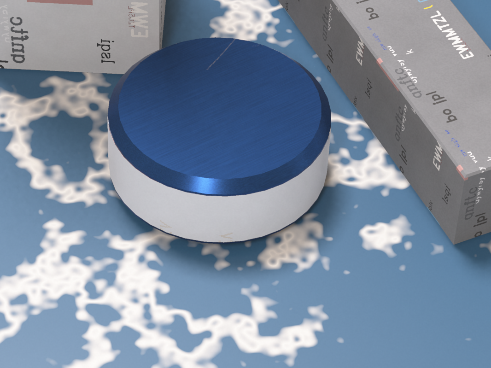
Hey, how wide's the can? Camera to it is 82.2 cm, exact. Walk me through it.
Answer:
Depth = 82.2 cm (from the question)
Endpoints: (108, 140), (329, 140)
Apparent size = 329 - 108 = 221 px
Focal length ~ 1920 px
Real size = depth * apparent size / focal length = 82.2 * 221 / 1920 = 9.5 cm
